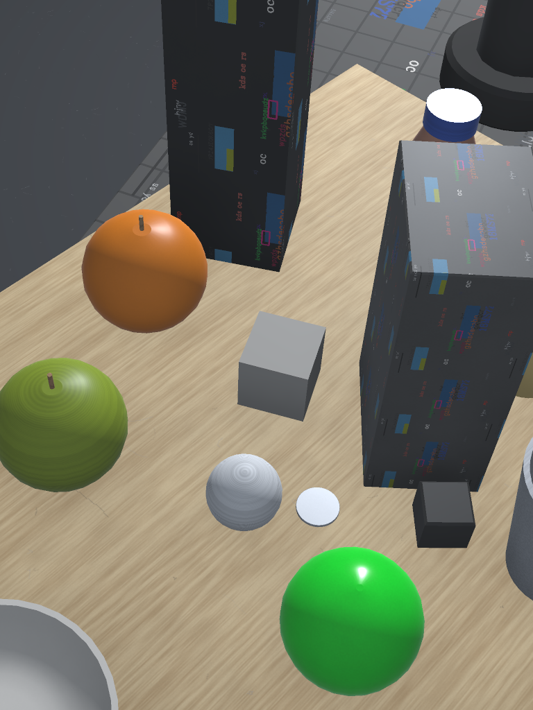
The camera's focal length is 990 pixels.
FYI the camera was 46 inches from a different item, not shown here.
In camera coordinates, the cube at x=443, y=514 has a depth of 19.9 inches.
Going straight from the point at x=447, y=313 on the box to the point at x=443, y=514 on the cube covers 4.9 inches.
